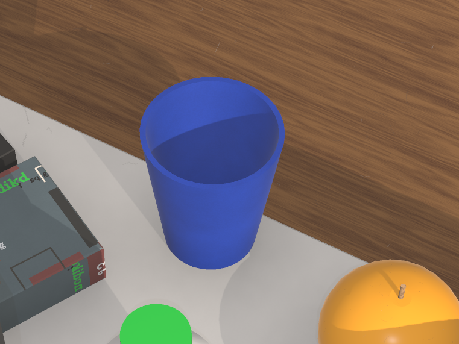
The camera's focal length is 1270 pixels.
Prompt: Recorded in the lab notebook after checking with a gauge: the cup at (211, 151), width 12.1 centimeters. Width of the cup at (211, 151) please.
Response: 12.1 centimeters

